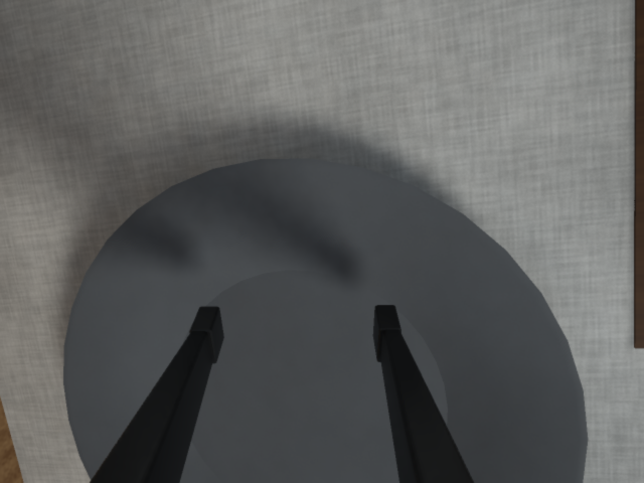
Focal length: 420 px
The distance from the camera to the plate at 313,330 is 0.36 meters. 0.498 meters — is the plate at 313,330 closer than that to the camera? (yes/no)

yes

